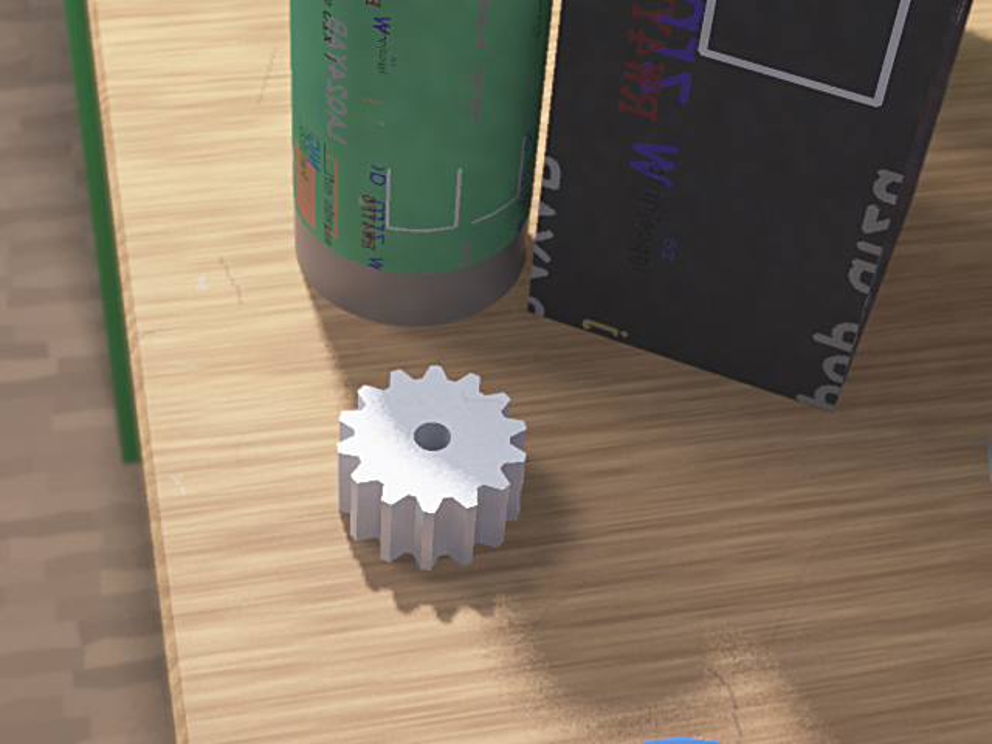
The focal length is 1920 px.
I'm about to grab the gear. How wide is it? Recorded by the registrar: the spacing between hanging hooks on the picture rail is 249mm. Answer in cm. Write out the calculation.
Depth: about 34.0 cm
Edges: (338, 462), (522, 474)
Size in pixels = sqrt((522 - 338)^2 + (474 - 462)^2) = 184 px
True size = depth * size in pixels / focal length = 34.0 * 184 / 1920 = 3.3 cm
